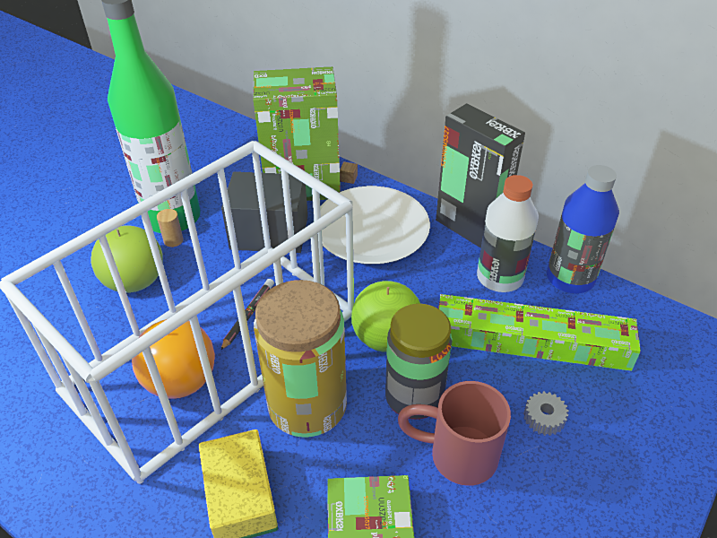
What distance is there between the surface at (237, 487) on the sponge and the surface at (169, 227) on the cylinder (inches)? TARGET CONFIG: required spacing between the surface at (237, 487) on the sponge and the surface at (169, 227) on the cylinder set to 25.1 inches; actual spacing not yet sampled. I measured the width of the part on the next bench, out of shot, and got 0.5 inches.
A straight line from the surface at (237, 487) on the sponge to the surface at (169, 227) on the cylinder would be 14.8 inches long.
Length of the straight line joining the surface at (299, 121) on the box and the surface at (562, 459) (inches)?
The straight-line distance between the surface at (299, 121) on the box and the surface at (562, 459) is 19.6 inches.
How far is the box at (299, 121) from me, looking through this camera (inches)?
Measured from the camera, the box at (299, 121) is 34.5 inches away.
